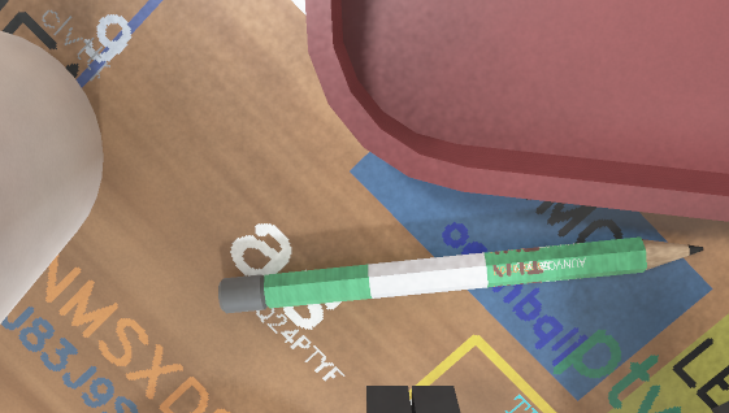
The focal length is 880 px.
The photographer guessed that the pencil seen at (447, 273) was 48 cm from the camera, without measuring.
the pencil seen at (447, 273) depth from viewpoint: 22 cm
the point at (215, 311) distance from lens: 23.4 cm
